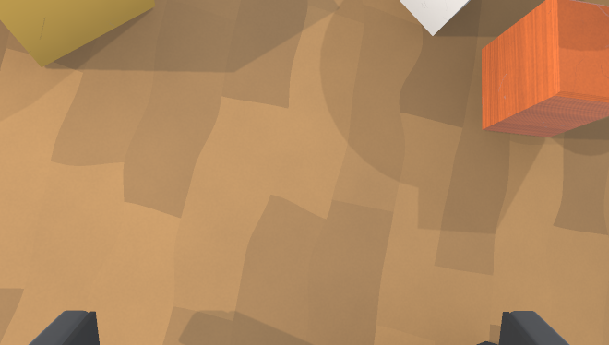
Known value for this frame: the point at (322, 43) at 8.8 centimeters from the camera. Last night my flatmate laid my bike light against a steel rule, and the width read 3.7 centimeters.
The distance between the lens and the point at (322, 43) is 8.8 centimeters.
